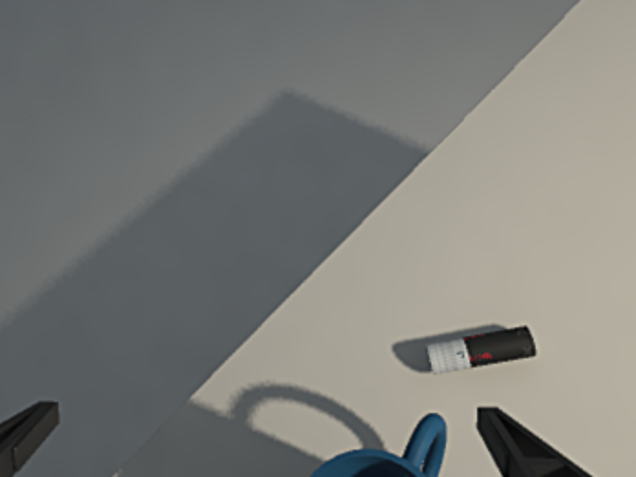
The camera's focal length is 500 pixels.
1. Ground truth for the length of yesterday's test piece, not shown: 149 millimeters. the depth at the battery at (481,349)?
348 millimeters
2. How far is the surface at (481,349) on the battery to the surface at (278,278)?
1248 millimeters
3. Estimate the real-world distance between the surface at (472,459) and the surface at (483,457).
7 millimeters
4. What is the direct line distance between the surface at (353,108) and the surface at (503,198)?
1608 millimeters
